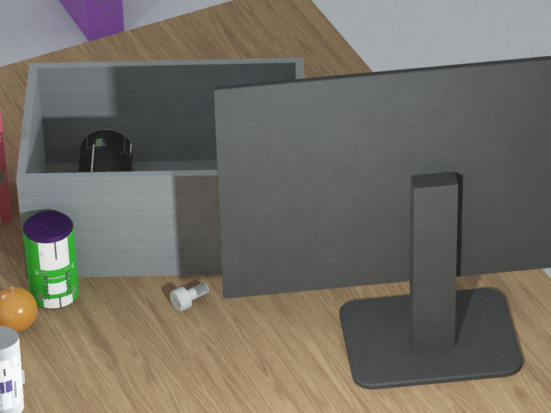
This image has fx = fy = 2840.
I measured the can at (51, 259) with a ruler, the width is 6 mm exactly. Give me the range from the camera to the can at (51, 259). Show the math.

6 mm can't be right, so I'll go by the picture.
Physical size ~ 6.5 cm
Endpoints: (26, 262), (75, 257)
Size in pixels = sqrt((75 - 26)**2 + (262 - 257)**2) = 49 px
Distance from the camera = focal length * physical size / size in pixels = 2840 * 6.5 / 49 = 376.7 cm
